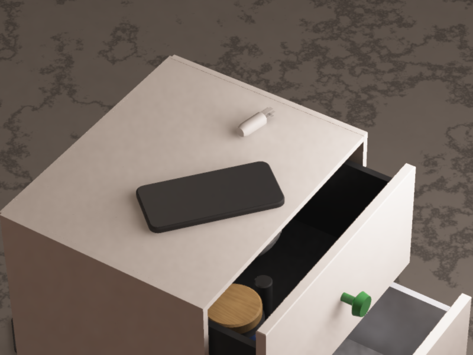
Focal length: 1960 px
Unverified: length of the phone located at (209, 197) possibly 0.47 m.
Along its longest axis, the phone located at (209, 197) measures 0.15 m.
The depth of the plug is 2.13 m.
